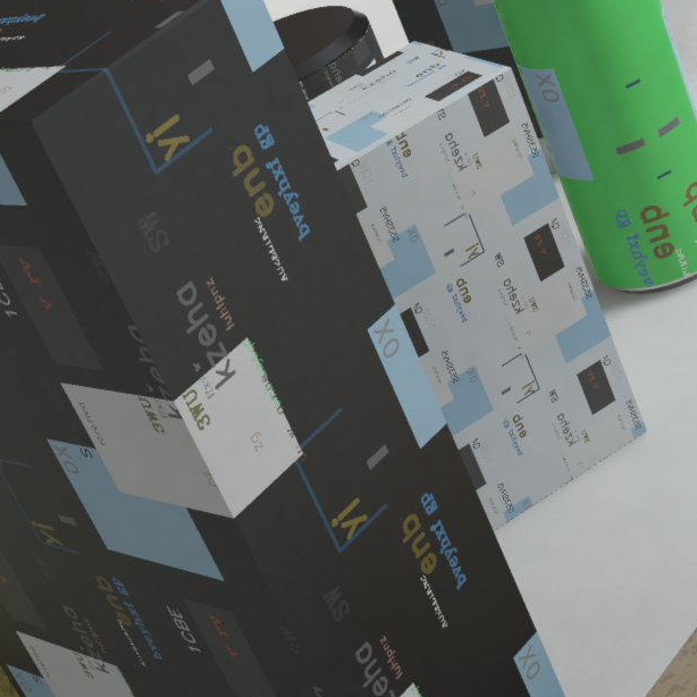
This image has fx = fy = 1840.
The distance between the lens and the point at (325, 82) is 68.4 cm.
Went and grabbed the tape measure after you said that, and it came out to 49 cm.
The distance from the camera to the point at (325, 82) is 49 cm.
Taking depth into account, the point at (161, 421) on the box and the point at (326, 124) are 13.9 cm apart.
